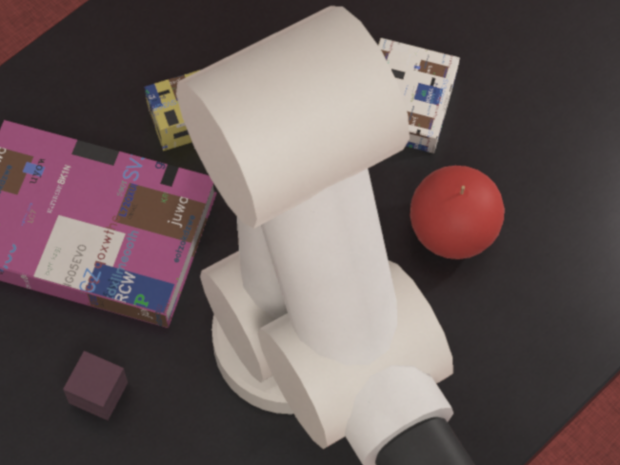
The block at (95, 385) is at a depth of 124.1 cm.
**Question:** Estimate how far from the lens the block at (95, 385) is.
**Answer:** 124.1 cm.

